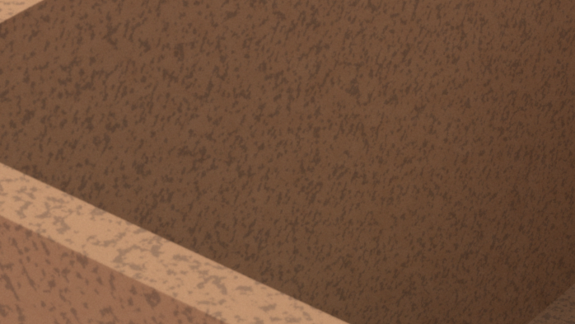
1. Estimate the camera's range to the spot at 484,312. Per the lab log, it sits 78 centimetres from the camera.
78 centimetres
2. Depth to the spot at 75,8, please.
~54.1 centimetres
